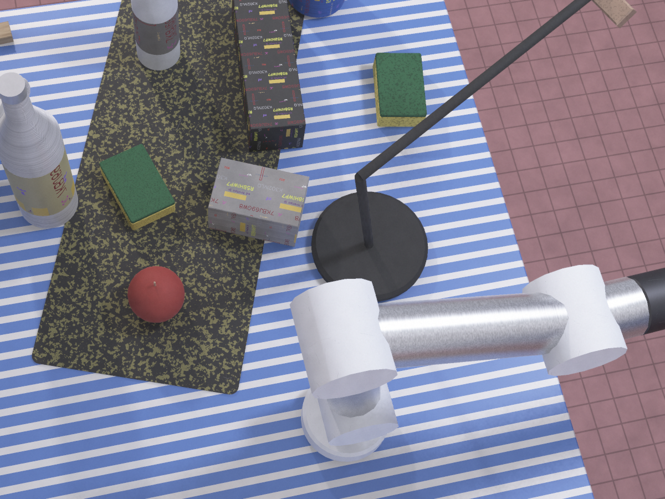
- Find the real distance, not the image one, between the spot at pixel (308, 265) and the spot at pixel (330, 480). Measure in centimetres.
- 28 cm
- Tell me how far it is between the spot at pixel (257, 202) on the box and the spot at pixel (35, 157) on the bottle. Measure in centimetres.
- 29 cm
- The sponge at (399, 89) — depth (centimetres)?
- 156 cm
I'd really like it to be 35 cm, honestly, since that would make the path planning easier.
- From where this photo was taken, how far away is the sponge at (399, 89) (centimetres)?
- 156 cm
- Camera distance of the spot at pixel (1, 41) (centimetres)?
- 156 cm
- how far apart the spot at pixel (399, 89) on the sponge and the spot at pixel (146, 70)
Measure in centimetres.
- 35 cm
